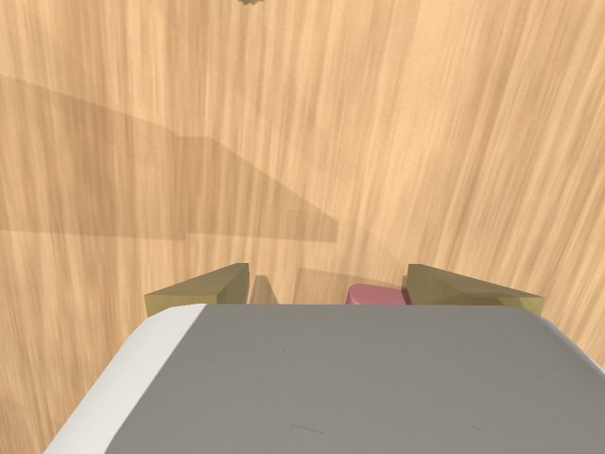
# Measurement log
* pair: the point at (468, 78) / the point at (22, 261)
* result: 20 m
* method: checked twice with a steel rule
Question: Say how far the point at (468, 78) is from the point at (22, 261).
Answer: It looks closer to 20 centimeters, so I'd double-check that 20 m.

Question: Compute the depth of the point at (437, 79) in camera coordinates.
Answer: ~12.8 centimeters.

